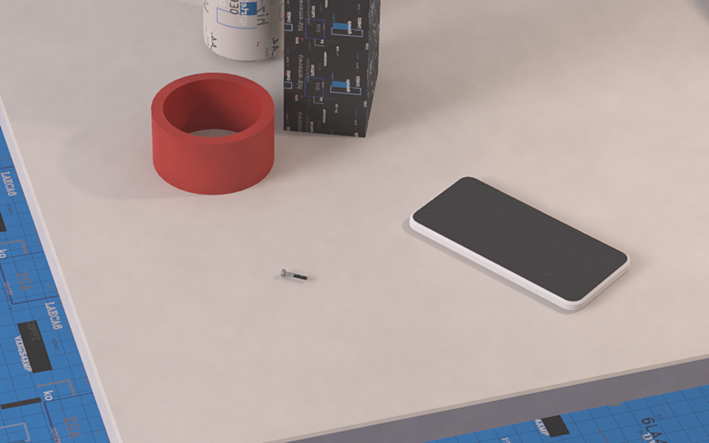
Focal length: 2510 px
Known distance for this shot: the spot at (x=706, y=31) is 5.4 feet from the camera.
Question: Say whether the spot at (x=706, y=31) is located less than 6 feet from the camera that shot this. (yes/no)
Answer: Yes.

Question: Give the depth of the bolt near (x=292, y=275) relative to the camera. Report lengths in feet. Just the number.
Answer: 4.7

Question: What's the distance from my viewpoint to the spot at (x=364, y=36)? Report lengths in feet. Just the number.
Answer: 4.9

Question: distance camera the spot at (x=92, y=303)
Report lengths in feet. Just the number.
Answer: 4.6

